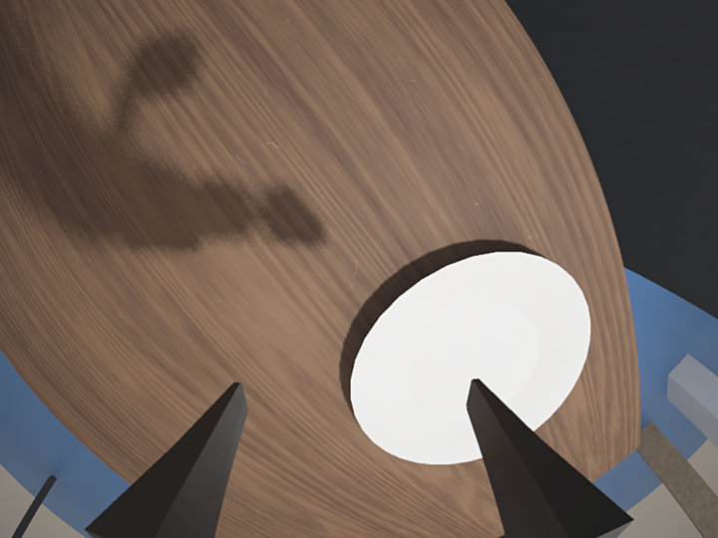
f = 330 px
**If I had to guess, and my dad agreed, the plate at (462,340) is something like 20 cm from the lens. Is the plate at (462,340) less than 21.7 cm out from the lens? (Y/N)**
N.

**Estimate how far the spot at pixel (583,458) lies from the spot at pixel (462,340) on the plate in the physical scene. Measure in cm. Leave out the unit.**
34.4

